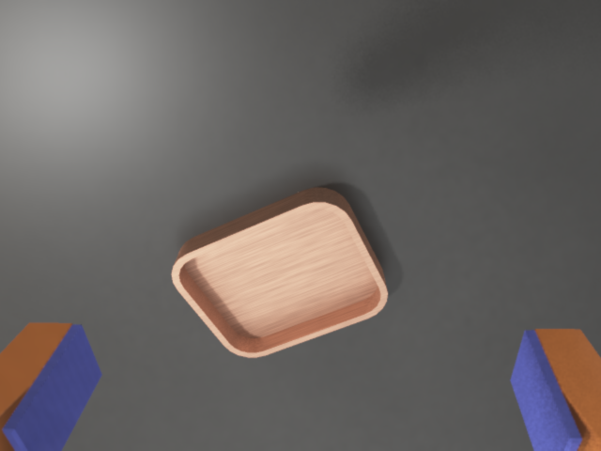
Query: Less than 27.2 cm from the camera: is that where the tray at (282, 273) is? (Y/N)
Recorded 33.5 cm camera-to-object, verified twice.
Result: N
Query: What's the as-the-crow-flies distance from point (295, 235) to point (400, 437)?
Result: 24.4 cm
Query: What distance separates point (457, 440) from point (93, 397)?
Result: 32.3 cm
